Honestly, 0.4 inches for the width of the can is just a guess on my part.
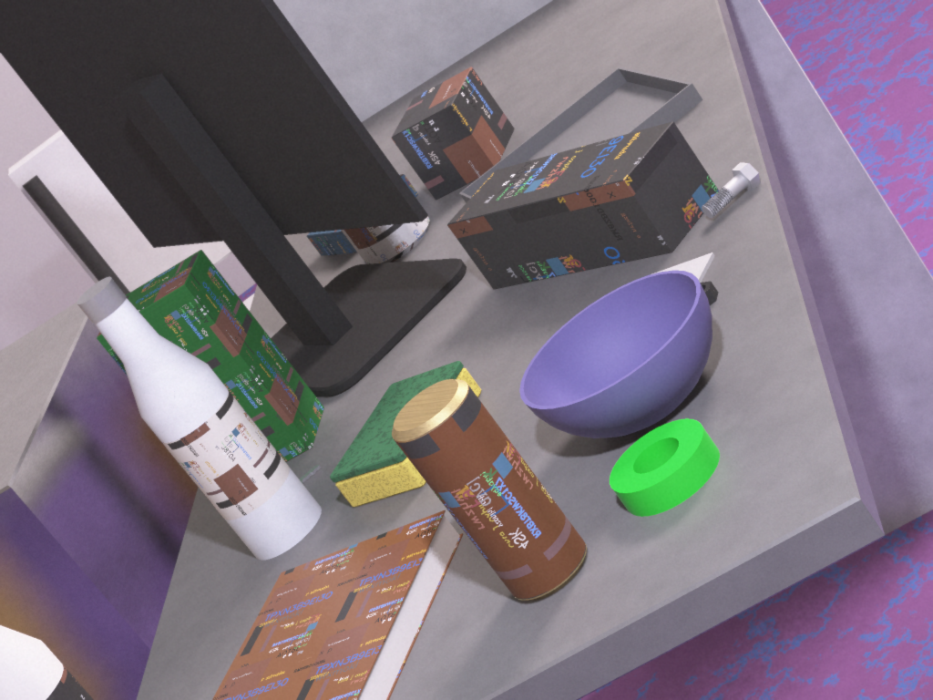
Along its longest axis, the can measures 5.5 inches.
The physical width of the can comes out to 2 inches.
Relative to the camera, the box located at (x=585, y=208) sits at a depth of 61.5 inches.
